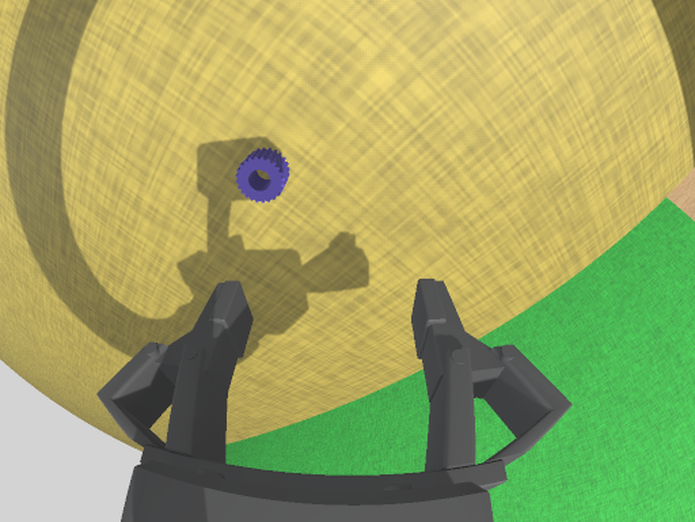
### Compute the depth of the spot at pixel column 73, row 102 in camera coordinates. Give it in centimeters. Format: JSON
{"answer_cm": 12.1}

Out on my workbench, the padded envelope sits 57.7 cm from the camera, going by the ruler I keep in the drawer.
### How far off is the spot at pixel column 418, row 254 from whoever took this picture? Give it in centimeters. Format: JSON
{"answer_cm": 19.7}

